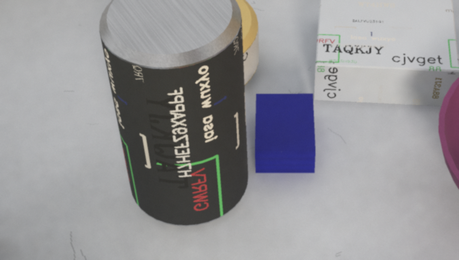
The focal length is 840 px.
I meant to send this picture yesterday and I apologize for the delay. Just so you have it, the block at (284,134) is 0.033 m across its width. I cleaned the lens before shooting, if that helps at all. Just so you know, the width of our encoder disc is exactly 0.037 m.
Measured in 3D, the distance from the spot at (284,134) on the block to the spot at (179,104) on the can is 0.104 m.
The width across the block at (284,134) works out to 0.033 m.
